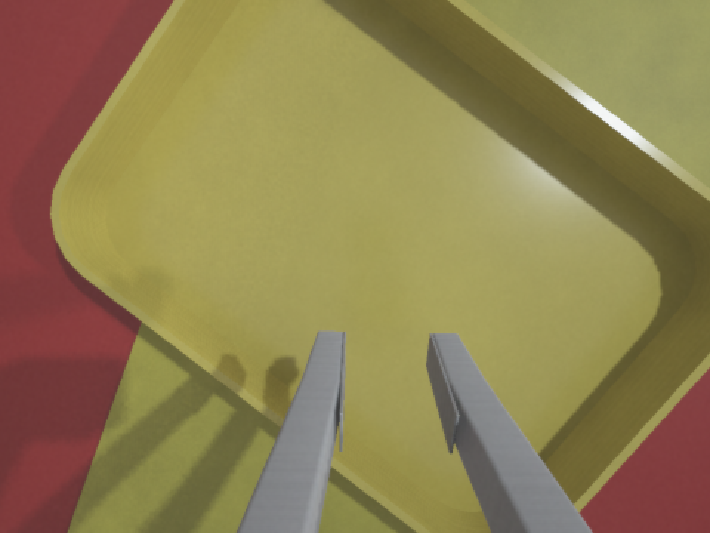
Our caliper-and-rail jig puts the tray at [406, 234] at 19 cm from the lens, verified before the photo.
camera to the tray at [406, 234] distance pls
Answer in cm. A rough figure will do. 19 cm.
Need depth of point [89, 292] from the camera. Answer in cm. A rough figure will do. 20 cm.
